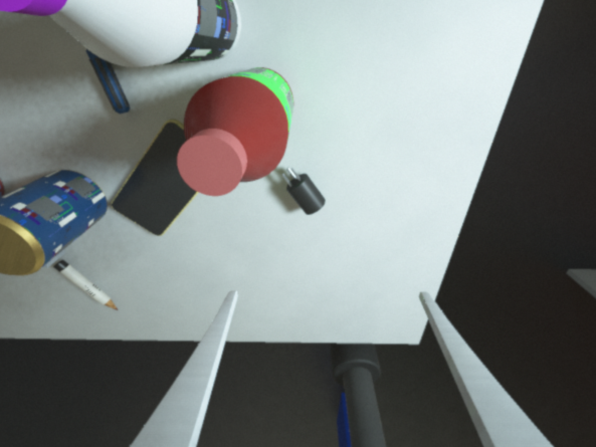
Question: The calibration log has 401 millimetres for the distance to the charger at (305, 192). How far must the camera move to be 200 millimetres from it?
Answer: It works out to 201 millimetres.

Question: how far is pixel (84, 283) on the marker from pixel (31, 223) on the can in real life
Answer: It comes to 242 millimetres.

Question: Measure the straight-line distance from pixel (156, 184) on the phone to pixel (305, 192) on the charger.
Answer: Straight line: 226 millimetres.

